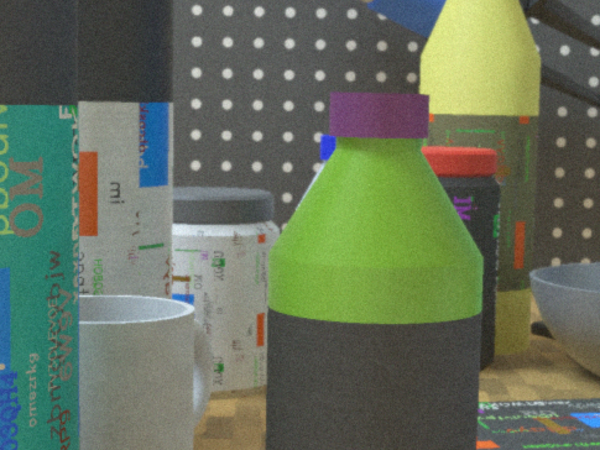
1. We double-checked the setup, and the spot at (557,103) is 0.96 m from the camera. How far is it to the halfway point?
0.48 m
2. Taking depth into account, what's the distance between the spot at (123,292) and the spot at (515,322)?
0.3 m
